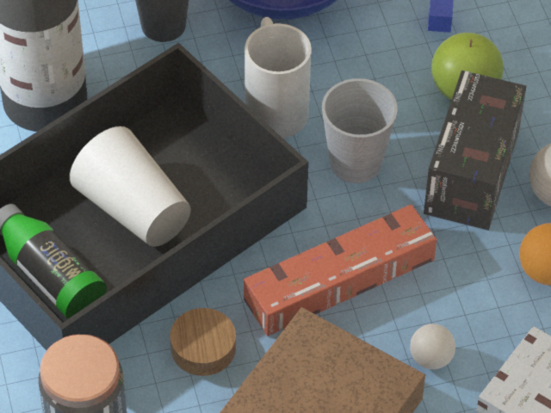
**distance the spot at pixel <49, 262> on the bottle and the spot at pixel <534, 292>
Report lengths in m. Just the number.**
0.47

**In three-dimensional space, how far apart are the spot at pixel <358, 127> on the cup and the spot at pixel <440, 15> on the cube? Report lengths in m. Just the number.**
0.18

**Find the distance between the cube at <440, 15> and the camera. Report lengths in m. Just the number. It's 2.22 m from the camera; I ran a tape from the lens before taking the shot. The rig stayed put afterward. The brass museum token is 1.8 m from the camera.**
2.22

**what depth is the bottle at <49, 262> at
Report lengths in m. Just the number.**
1.99

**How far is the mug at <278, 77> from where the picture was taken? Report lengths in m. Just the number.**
2.07

